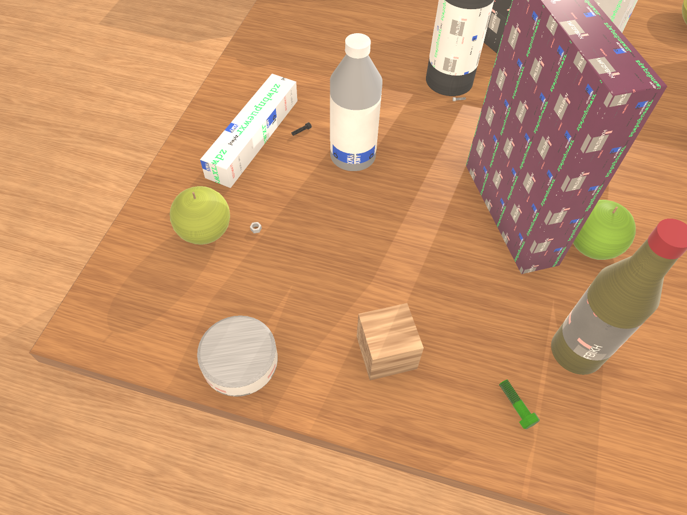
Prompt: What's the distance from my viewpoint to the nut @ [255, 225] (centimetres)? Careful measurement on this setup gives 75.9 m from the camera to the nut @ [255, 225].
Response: About 75.9 cm, going by the photo. Is 75.9 m a typo?

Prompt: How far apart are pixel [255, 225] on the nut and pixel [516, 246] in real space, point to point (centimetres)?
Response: Straight line: 33.5 cm.

